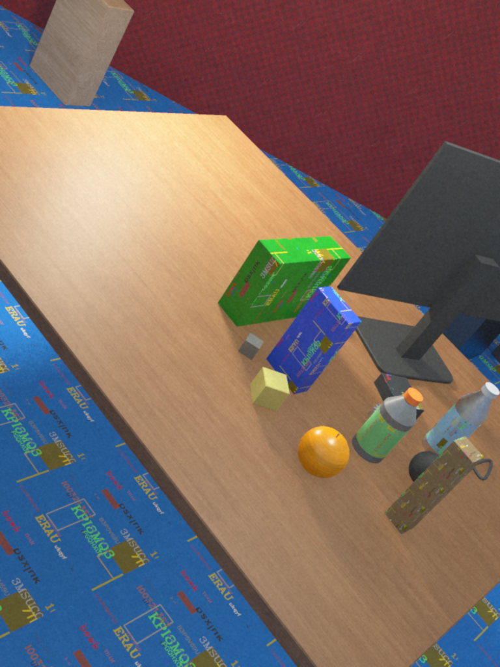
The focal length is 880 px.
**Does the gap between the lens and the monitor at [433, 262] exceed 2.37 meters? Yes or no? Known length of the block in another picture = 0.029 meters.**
no

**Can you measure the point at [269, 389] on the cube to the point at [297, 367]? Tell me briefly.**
0.11 meters or so.

